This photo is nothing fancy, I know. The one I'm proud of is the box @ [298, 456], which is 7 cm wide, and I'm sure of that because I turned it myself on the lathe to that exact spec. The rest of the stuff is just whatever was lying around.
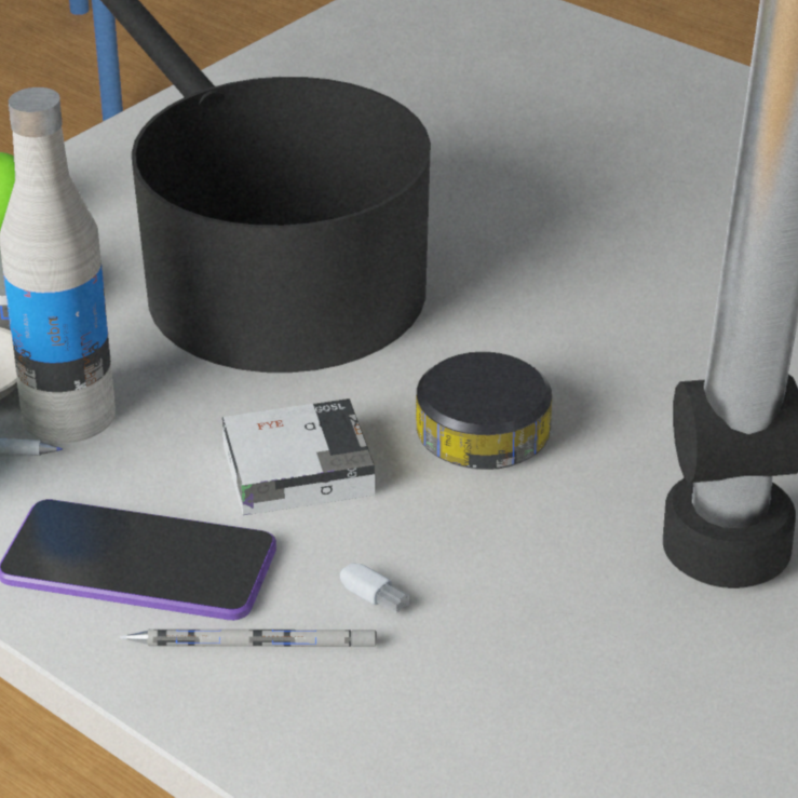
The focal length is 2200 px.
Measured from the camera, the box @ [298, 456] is 111 cm away.
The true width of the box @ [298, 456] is 7 cm.
